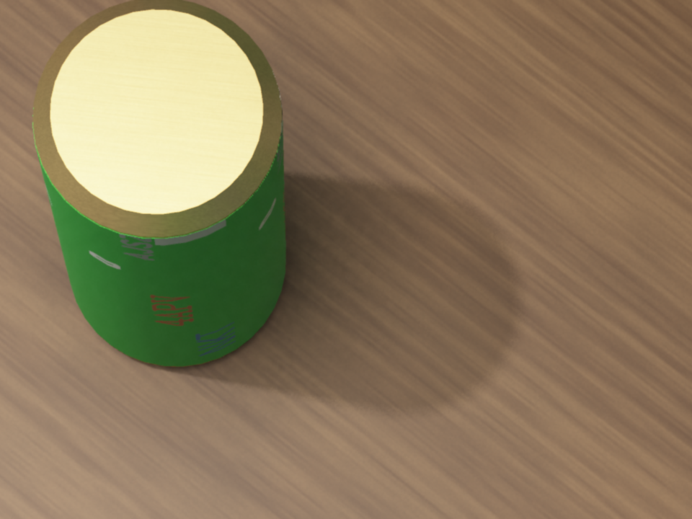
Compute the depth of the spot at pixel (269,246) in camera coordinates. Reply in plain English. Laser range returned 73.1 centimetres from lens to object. It's 73.1 centimetres away.
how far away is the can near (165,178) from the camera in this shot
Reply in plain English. That's 67.8 centimetres.
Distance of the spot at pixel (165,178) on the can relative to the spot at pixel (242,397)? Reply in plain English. 11.5 centimetres
